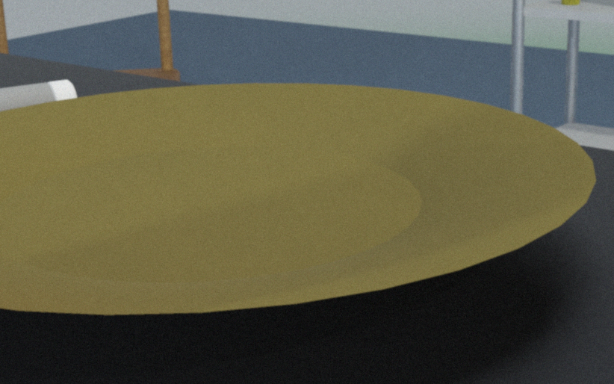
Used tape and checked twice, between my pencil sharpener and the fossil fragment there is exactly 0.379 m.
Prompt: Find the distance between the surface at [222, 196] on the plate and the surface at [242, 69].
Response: Straight line: 4.756 m.

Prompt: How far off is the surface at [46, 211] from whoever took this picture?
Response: The depth is 0.325 m.

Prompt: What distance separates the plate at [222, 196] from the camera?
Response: That's 0.333 m.

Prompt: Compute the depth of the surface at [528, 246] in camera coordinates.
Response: It's about 0.298 m away.

